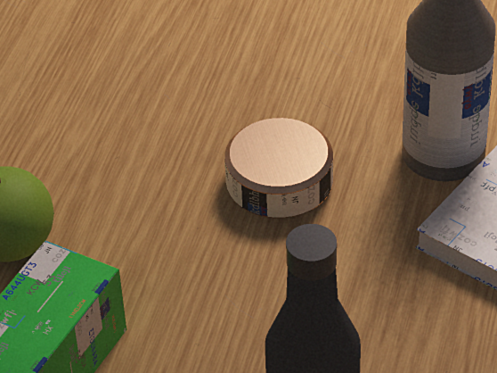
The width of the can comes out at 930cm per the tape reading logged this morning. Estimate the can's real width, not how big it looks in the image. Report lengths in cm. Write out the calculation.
930cm can't be right, so I'll go by the picture.
Depth ≈ 136.2 cm
Endpoints: (225, 167), (332, 167)
Size in pixels = 332 − 225 = 107 px
Focal length ≈ 1760 px
Real size = depth × size in pixels ÷ focal length = 136.2 × 107 ÷ 1760 = 8.3 cm
